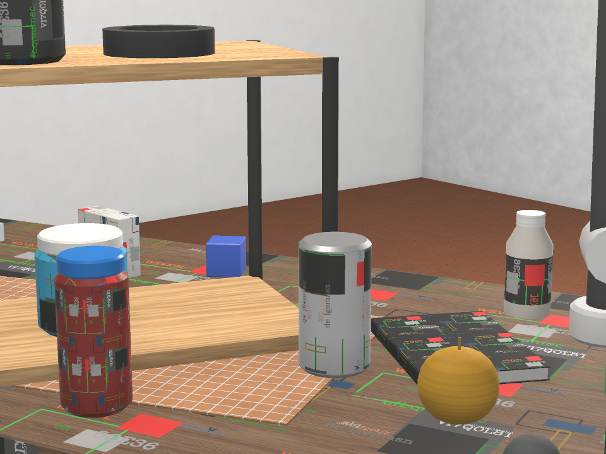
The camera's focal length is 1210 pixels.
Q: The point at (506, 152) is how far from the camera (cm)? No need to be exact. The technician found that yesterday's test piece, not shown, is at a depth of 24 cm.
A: 495
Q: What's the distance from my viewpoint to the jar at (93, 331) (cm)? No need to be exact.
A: 98
